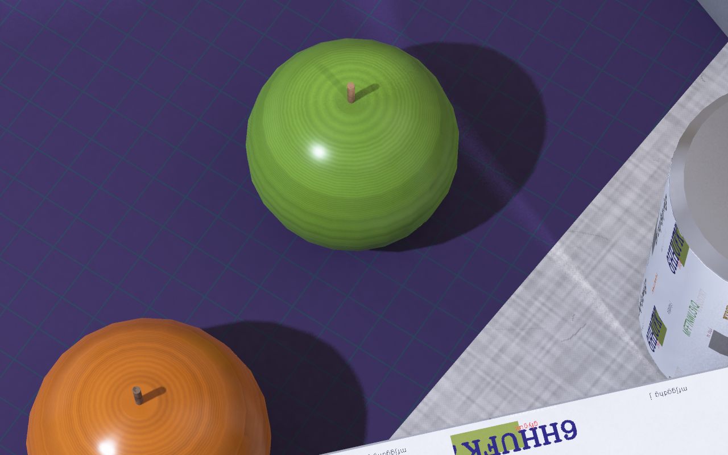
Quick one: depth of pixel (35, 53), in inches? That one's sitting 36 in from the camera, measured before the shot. 36 in
